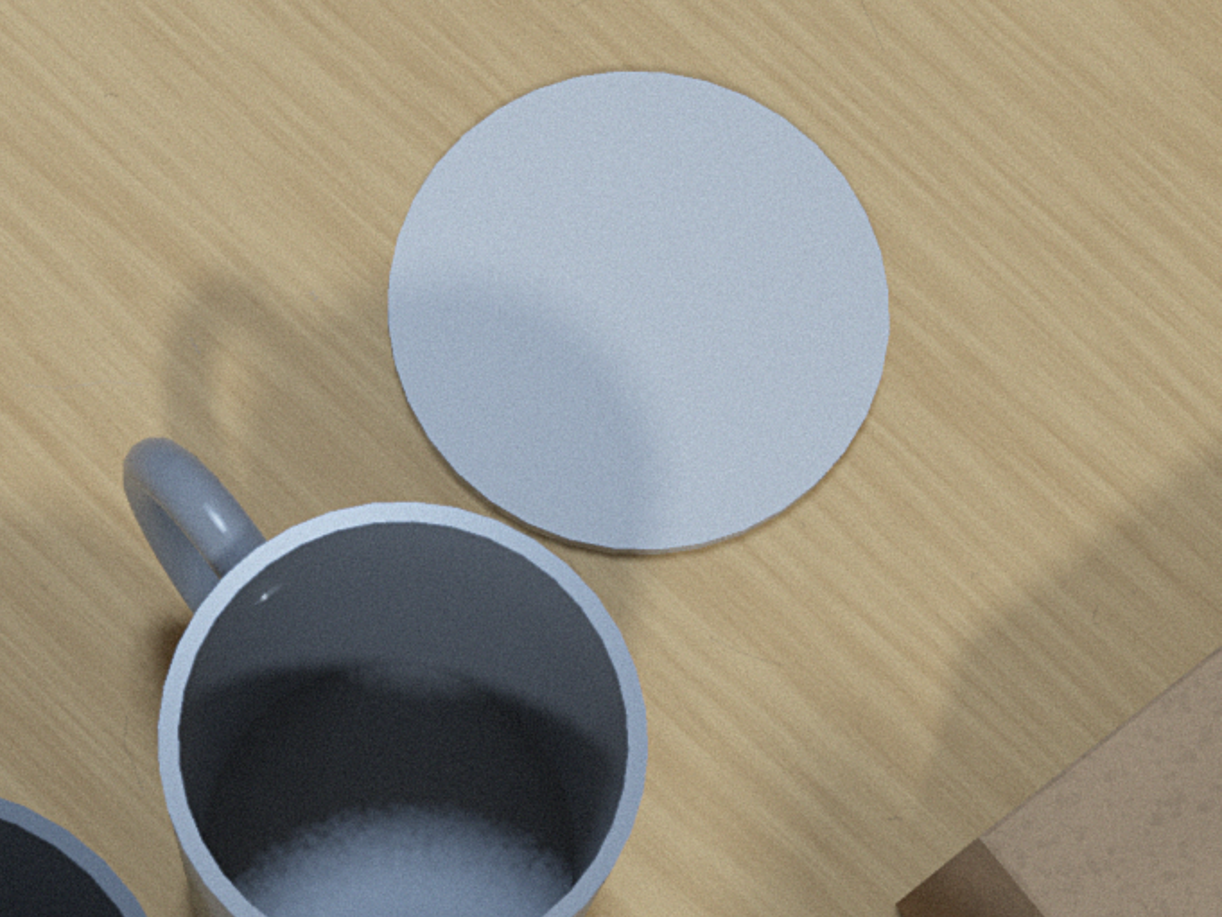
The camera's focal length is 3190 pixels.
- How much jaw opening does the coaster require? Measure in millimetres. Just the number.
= 96
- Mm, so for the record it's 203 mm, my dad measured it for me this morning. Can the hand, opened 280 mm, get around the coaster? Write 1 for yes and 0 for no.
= 1
